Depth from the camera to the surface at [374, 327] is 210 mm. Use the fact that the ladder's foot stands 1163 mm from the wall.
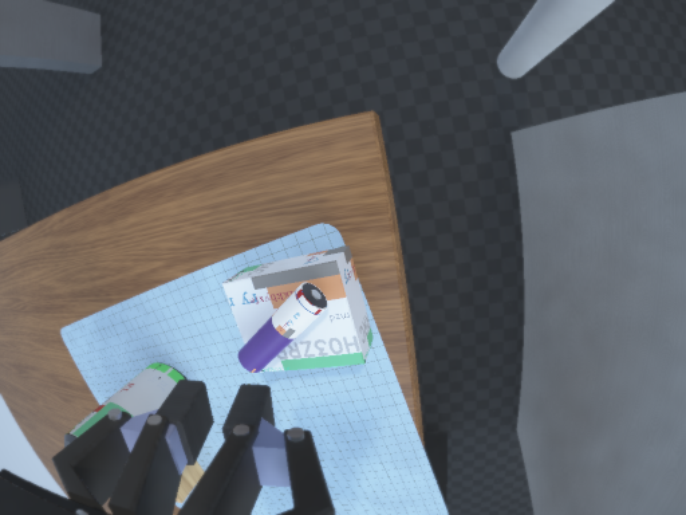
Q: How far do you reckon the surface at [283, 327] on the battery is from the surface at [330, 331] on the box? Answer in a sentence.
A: It comes to 27 mm.
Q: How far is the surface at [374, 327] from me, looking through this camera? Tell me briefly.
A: 210 mm from the camera.
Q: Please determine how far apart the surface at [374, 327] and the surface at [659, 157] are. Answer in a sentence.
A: It comes to 321 mm.
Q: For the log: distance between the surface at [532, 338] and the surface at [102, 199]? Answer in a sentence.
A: It comes to 979 mm.
